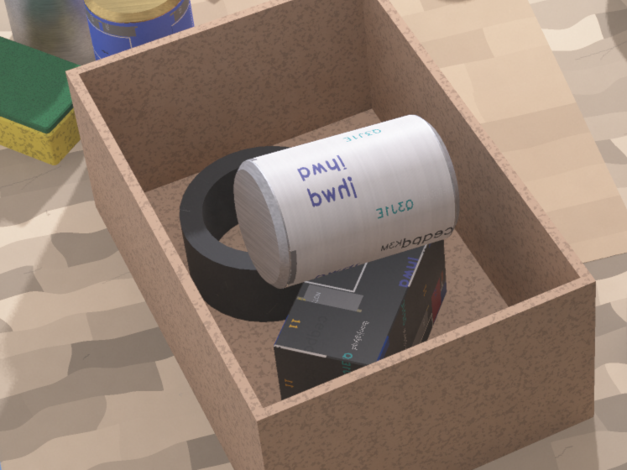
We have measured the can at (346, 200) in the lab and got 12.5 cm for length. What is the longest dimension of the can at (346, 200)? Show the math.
True size = 12.5 cm (your figure)
So the length is 12.5 cm.
